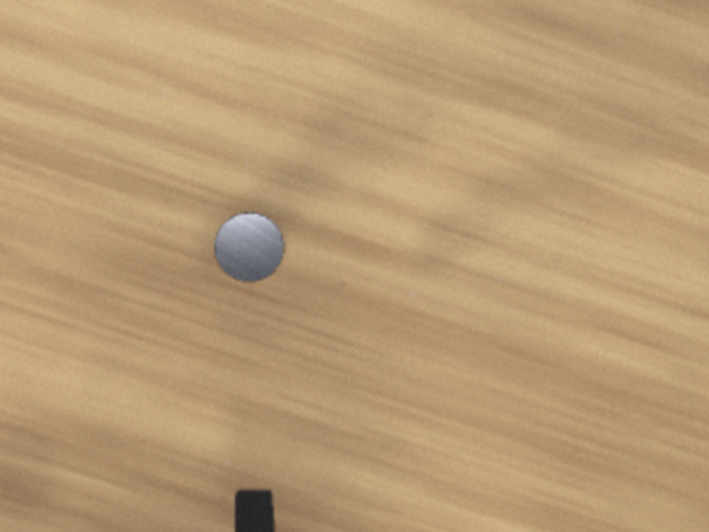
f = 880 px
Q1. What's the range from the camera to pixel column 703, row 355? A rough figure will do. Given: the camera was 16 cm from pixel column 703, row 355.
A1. 16 cm

